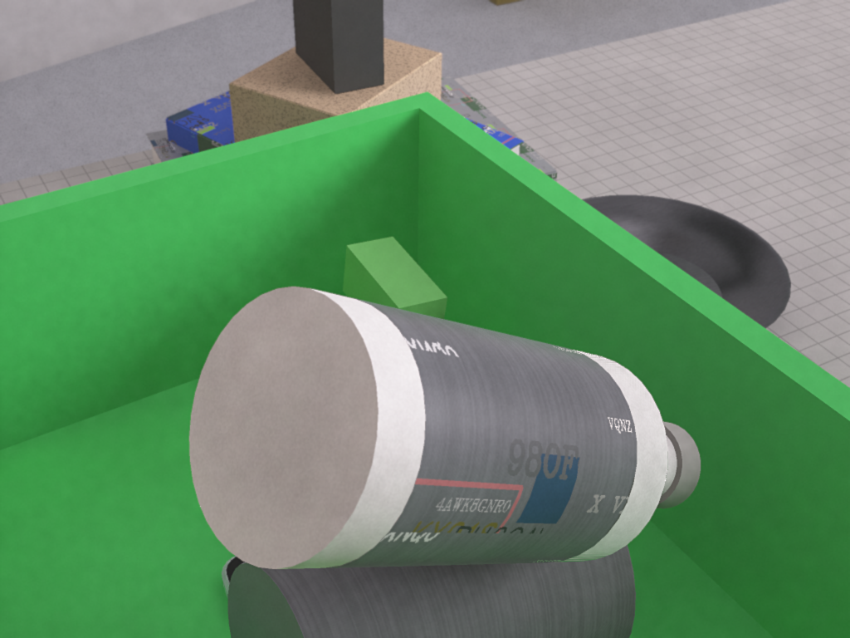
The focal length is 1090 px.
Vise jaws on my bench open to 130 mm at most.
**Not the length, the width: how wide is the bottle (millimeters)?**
I'd say 61 mm.

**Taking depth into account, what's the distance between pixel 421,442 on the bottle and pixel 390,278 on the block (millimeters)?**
It's about 235 mm.

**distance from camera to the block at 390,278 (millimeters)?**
Depth: 469 mm.

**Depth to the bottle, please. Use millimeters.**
Around 239 mm.

